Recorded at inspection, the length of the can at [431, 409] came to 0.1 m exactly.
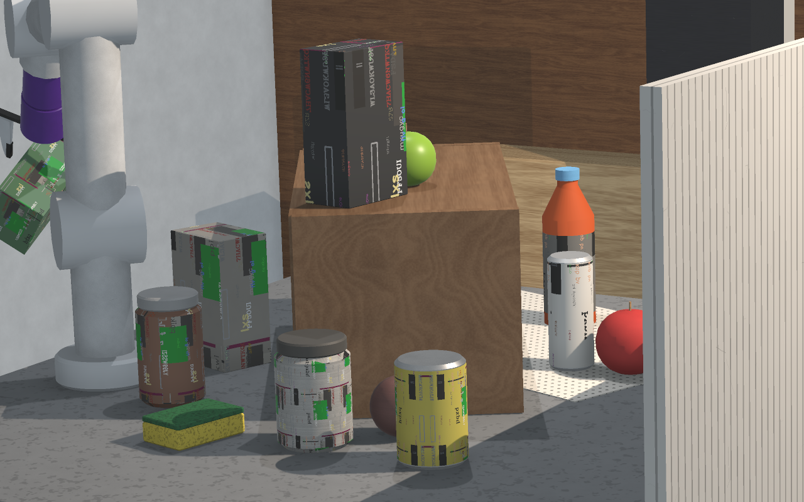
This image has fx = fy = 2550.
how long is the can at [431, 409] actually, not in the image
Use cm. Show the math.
True size: about 10.0 cm (as stated)
Answer: 10.0 cm
